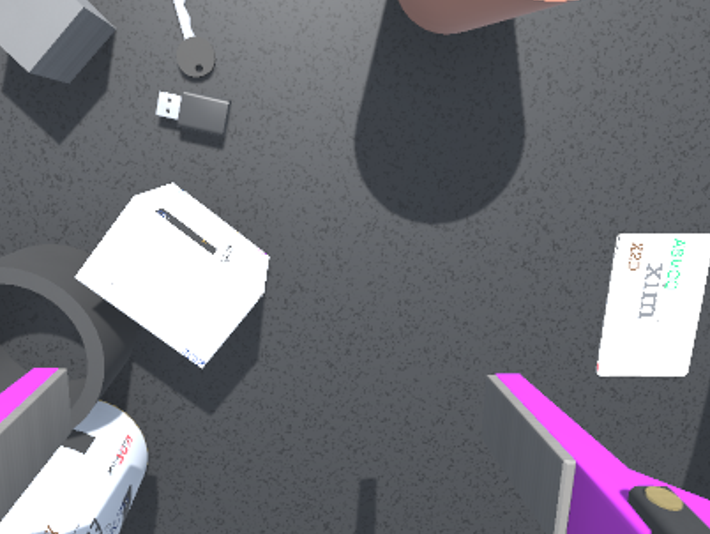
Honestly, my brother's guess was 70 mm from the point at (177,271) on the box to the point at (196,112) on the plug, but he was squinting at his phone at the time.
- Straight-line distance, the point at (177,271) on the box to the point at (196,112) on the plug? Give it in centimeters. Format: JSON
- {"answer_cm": 8.8}
